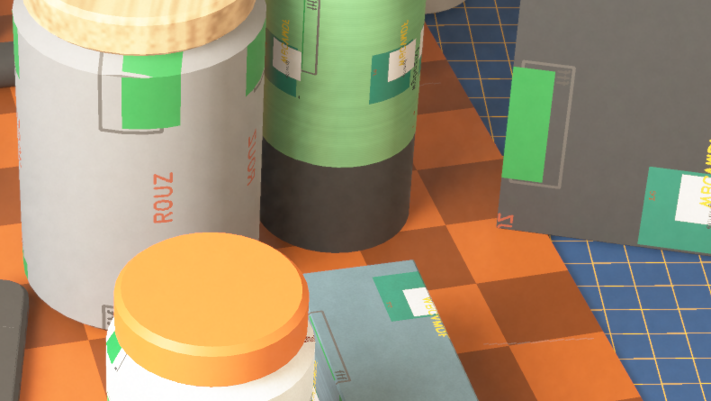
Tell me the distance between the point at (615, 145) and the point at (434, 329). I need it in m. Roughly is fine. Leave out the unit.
0.13
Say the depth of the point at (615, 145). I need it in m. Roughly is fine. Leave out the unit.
0.89
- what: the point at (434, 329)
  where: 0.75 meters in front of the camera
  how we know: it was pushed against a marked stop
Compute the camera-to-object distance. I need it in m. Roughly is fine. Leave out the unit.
0.75
